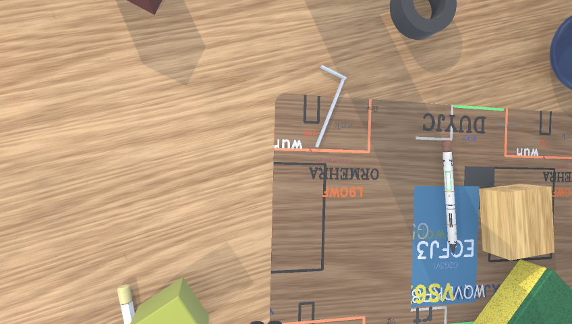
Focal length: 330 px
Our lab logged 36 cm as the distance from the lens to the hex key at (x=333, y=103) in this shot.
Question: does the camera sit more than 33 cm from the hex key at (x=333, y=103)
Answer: yes

